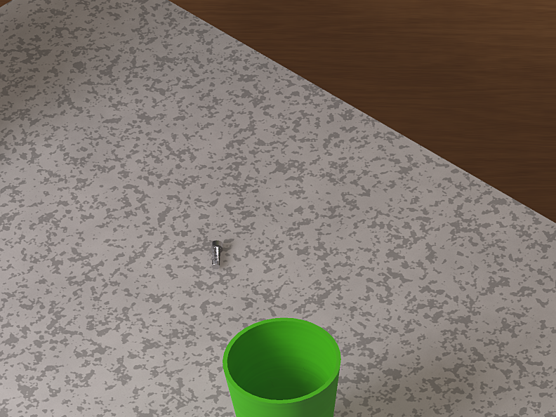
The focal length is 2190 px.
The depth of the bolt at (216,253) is 1.6 m.
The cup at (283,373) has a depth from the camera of 1.5 m.
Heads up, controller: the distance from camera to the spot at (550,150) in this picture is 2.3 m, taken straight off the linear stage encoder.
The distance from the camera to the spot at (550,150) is 2.3 m.
